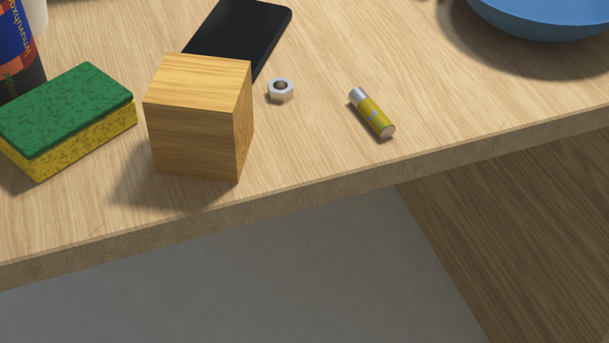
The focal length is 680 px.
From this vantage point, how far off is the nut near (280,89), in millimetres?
563 mm

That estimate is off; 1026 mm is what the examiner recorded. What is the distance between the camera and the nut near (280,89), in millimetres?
1026 mm

